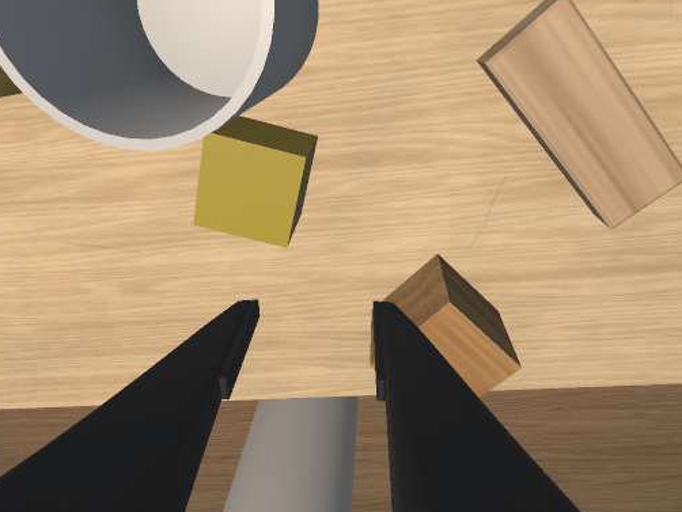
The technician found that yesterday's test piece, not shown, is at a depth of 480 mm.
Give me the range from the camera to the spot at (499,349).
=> approx. 198 mm
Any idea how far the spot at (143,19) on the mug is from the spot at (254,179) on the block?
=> approx. 80 mm
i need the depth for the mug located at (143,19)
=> approx. 192 mm
